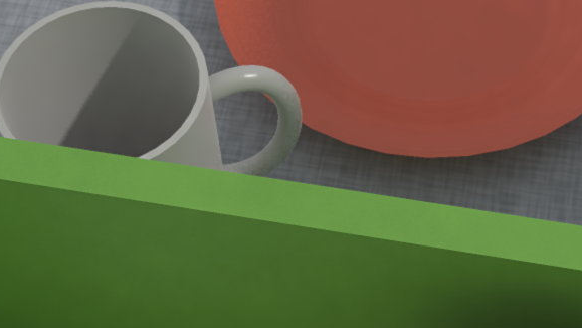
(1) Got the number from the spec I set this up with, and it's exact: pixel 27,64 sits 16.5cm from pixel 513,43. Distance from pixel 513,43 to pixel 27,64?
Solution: The vector from pixel 27,64 to pixel 513,43 has a length of 16.5cm.
